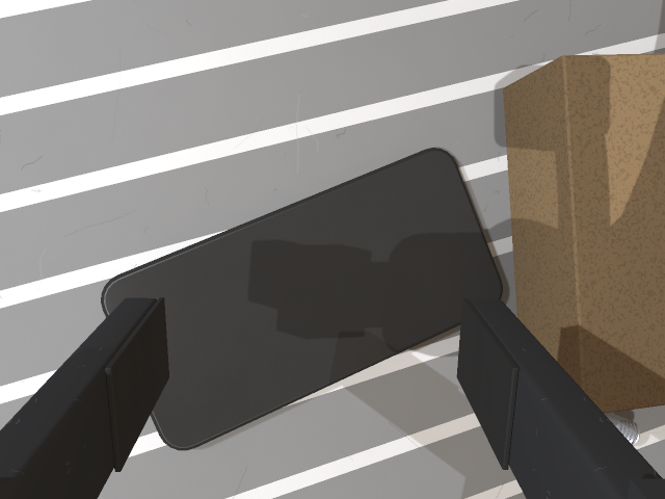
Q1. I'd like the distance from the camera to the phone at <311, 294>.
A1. 232mm

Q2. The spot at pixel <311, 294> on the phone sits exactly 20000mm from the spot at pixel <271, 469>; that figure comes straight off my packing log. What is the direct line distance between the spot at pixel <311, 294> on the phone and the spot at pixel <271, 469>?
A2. 20000mm can't be right. It looks like about 75mm.

